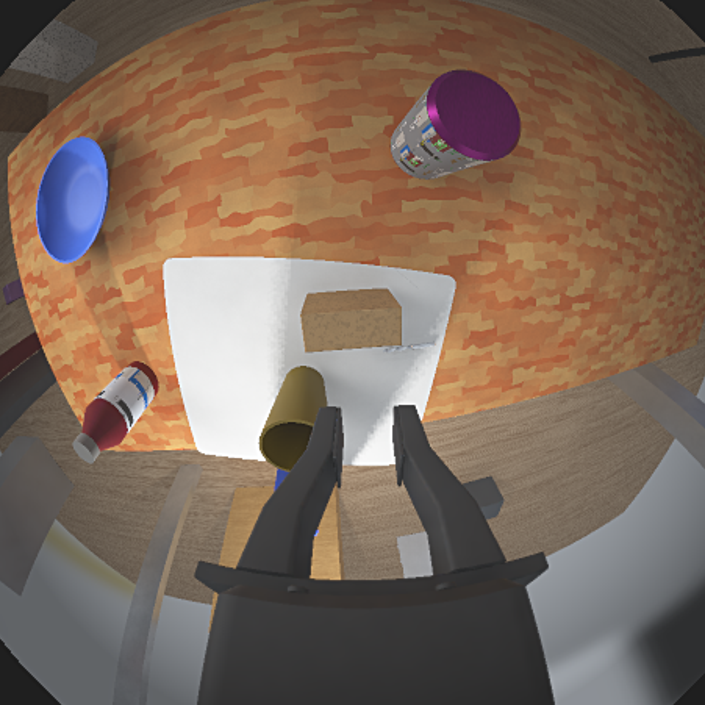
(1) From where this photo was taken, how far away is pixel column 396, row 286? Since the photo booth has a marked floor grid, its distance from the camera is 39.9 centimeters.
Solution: 39.9 centimeters
